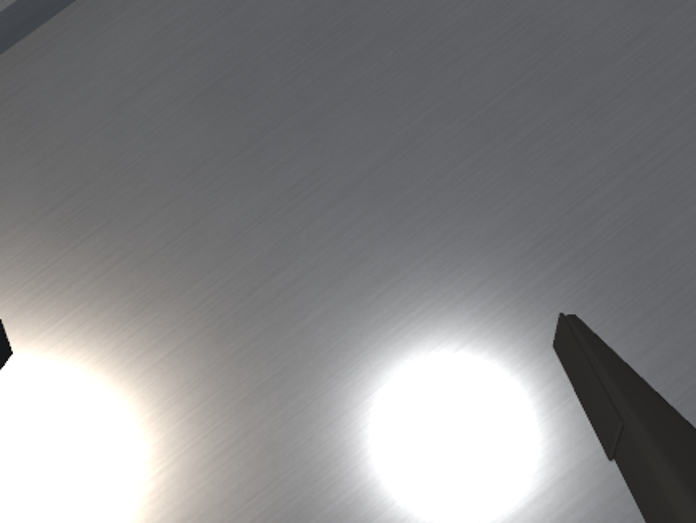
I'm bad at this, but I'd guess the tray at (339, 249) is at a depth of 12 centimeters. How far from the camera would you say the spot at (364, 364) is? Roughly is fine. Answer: 12 centimeters
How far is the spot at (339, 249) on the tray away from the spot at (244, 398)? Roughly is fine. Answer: 4 centimeters
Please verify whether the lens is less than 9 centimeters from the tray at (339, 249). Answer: no
